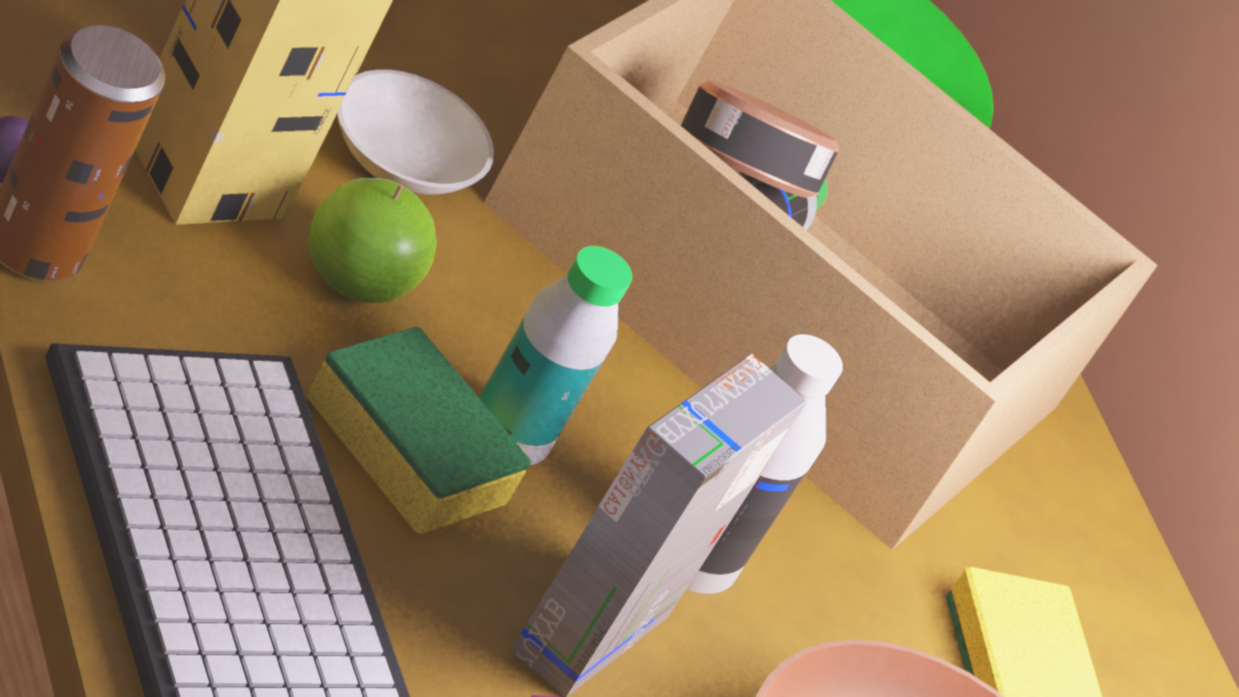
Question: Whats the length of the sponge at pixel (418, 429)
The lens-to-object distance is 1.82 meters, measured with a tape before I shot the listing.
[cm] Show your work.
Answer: Distance ≈ 182.0 cm (as stated)
Edge pixels: (352, 346), (484, 510)
Span in the image = √((484 − 352)² + (510 − 346)²) = 211 px
Focal length ≈ 3590 px
Actual span = distance × span in the image ÷ focal length = 182.0 × 211 ÷ 3590 = 10.7 cm
